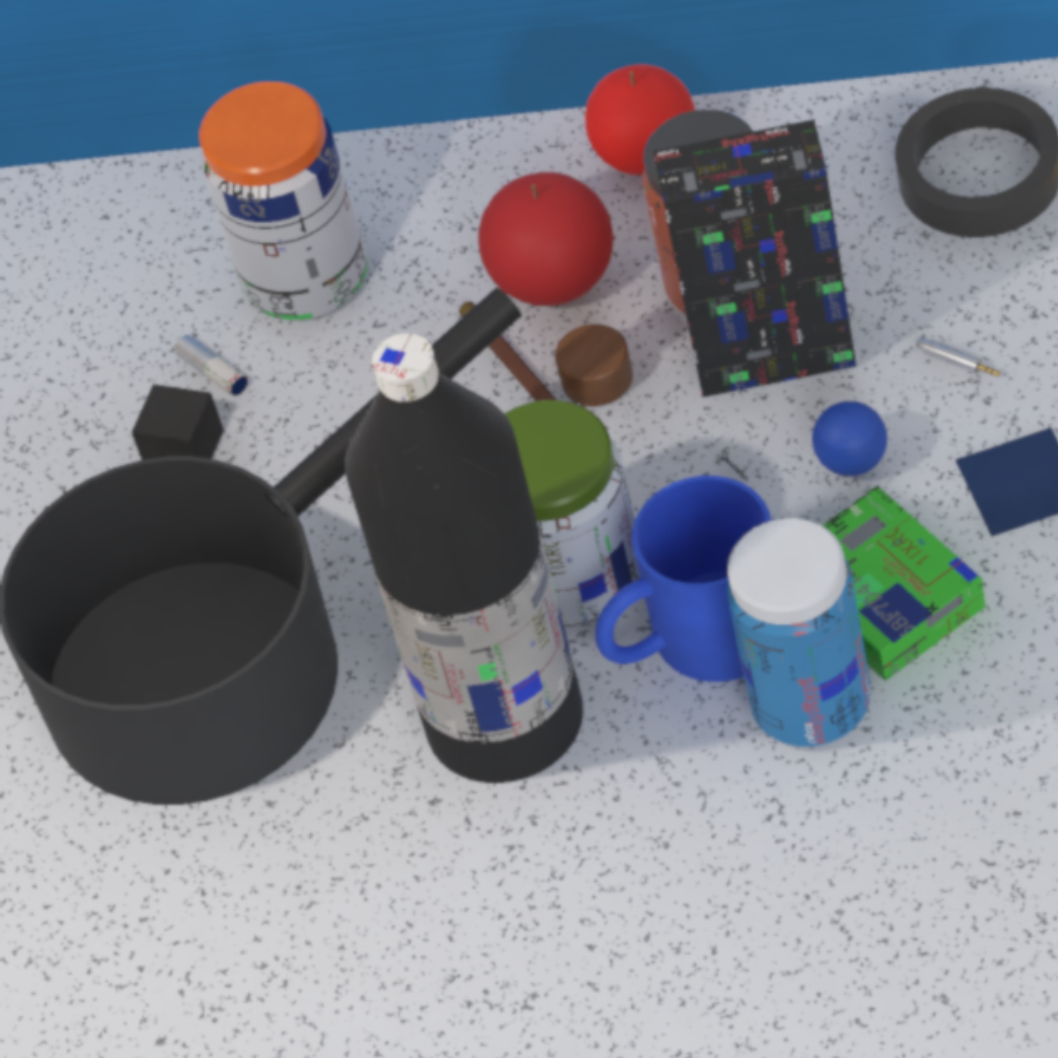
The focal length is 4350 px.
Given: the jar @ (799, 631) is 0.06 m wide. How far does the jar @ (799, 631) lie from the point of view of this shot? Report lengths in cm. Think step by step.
Actual size = 6.0 cm (from the question)
Edges: (739, 644), (857, 620)
Apparent size = √((857 - 739)² + (644 - 620)²) = 120 px
Depth = focal length · actual size / apparent size = 4350 · 6.0 / 120 = 217.5 cm
